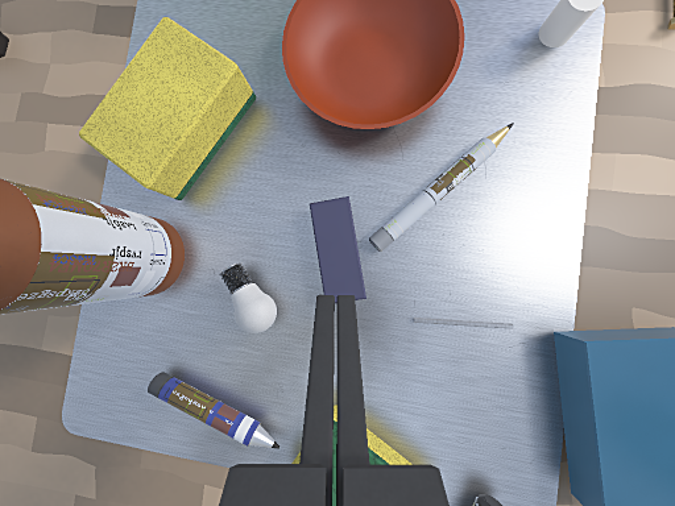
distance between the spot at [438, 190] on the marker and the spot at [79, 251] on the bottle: 19.9 cm.
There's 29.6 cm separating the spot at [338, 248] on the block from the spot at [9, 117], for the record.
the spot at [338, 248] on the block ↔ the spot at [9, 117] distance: 29.6 cm.
